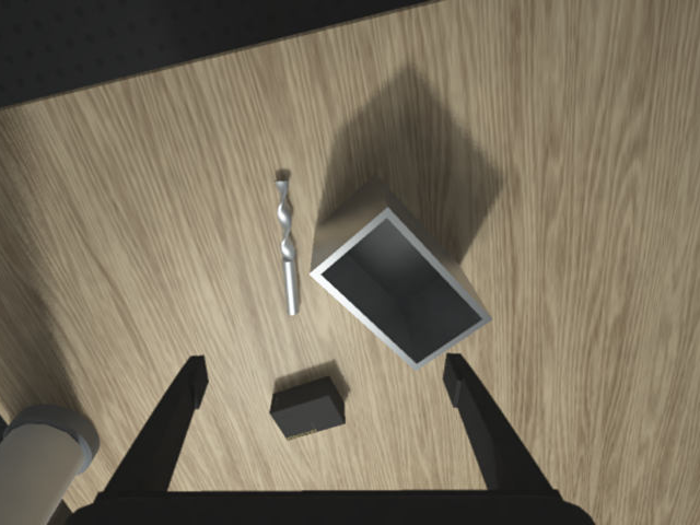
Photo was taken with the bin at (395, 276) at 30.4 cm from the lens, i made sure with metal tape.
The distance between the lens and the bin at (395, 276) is 30.4 cm.
